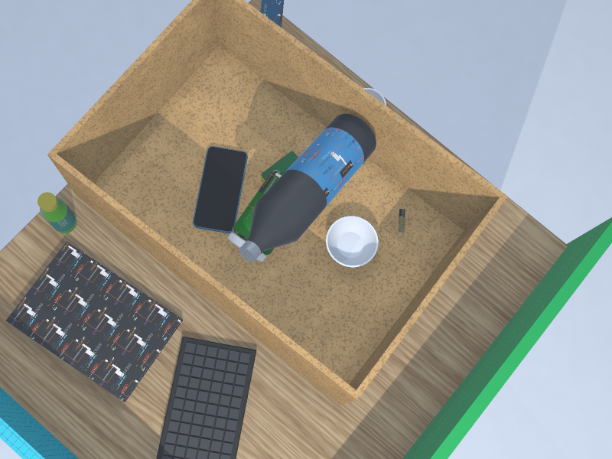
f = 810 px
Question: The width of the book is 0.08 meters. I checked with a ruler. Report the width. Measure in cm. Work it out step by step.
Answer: Physical span = 8.0 cm, as given
So the width is 8.0 cm.
